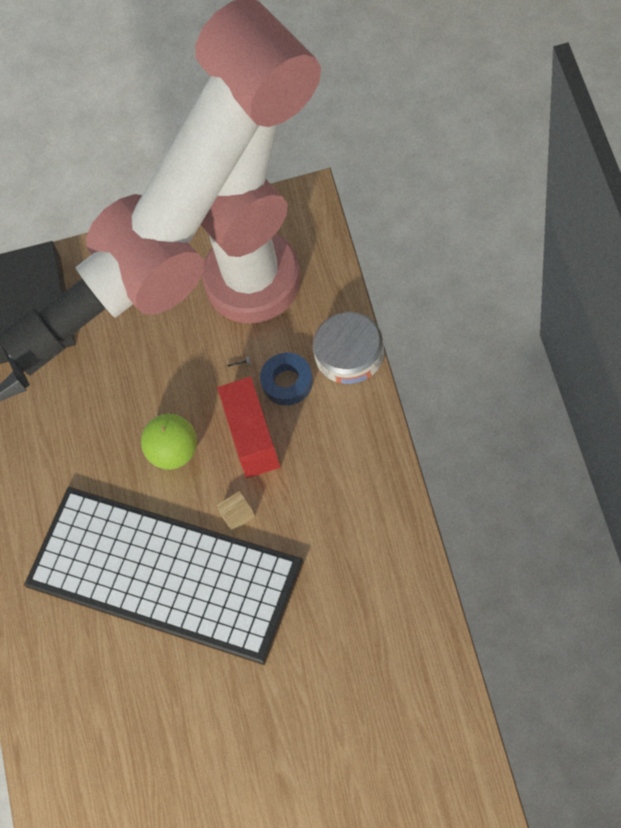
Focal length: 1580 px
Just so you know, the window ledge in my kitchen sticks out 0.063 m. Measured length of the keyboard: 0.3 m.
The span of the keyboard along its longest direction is 0.3 m.
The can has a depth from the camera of 1.9 m.
